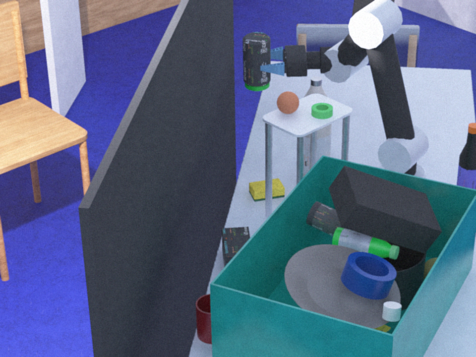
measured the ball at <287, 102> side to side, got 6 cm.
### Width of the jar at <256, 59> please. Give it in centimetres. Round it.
8

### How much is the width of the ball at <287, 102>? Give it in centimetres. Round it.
6

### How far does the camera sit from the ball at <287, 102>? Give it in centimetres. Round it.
299

